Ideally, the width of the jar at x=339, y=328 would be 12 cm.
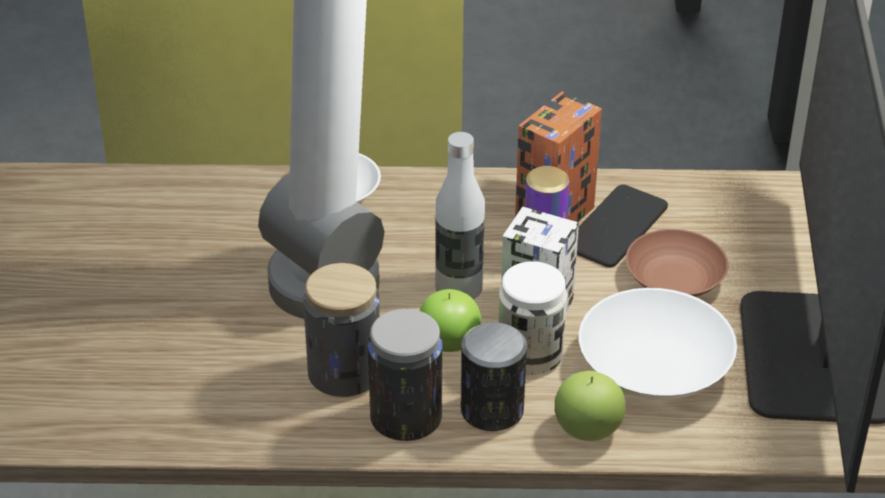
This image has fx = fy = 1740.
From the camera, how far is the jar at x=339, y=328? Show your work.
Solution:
Real span ≈ 7.6 cm
Endpoints: (305, 330), (370, 330)
Apparent span = 370 - 305 = 65 px
Distance from the camera = focal length · real span / apparent span = 1740 · 7.6 / 65 = 203.4 cm
